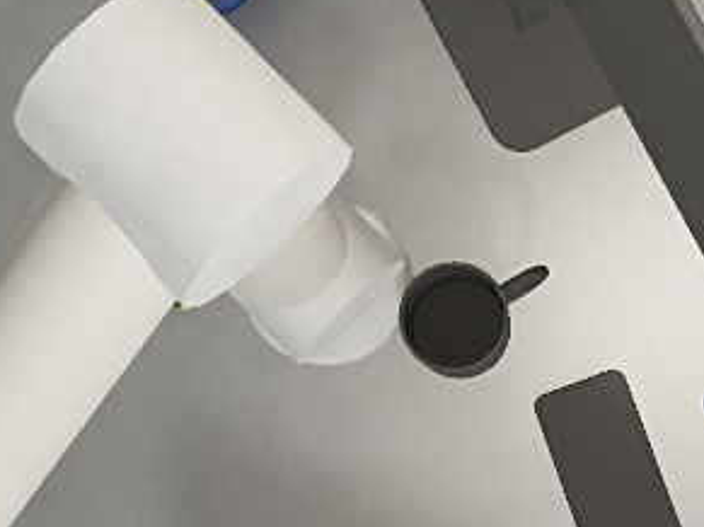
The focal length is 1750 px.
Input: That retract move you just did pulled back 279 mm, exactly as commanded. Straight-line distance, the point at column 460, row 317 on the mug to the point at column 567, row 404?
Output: Around 100 mm.
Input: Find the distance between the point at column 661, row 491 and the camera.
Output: Around 1240 mm.
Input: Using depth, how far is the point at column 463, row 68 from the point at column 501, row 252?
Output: Around 139 mm.
